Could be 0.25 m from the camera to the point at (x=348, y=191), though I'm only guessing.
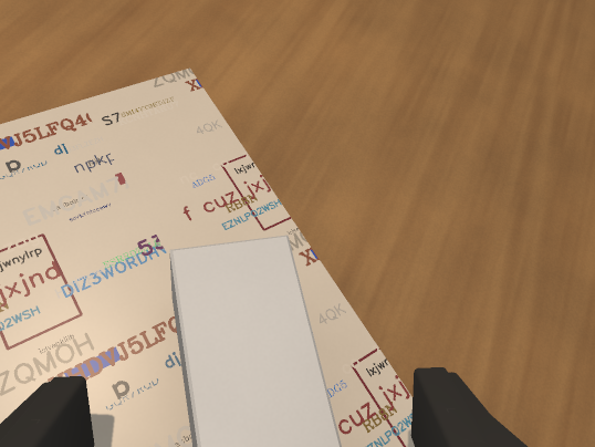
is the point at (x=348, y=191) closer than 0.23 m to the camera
Yep
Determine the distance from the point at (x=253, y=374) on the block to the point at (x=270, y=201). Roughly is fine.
0.07 m
